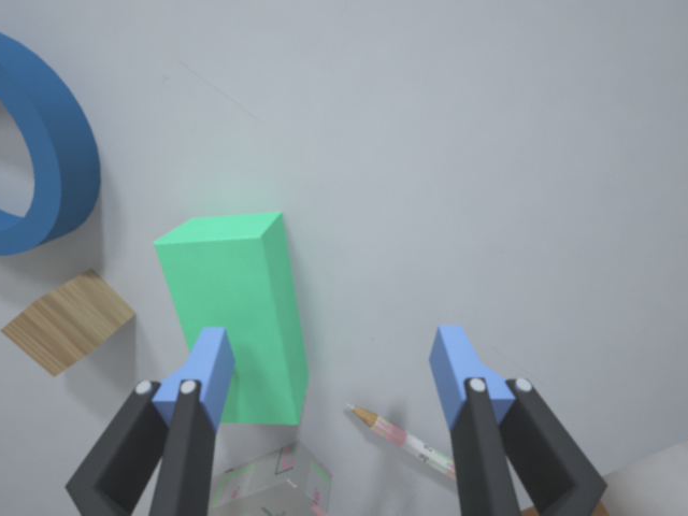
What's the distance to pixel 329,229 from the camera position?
About 166mm
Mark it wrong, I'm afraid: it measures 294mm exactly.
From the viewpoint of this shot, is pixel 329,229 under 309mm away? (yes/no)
Yes
